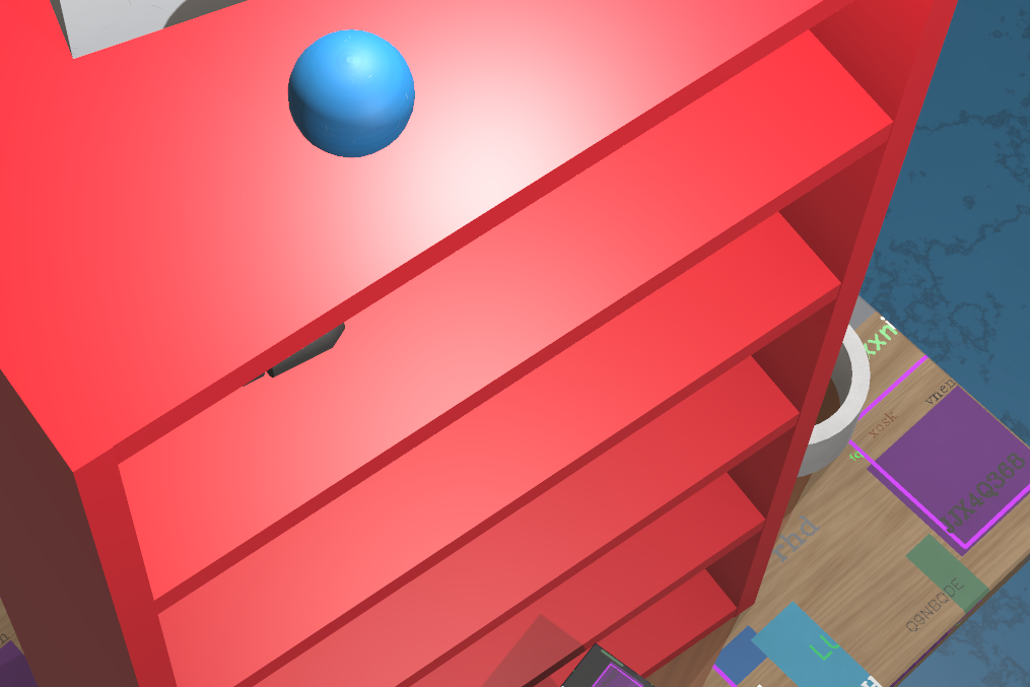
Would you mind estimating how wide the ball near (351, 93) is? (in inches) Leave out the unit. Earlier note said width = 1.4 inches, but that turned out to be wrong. 1.5
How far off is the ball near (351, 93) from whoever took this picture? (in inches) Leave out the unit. 30.9
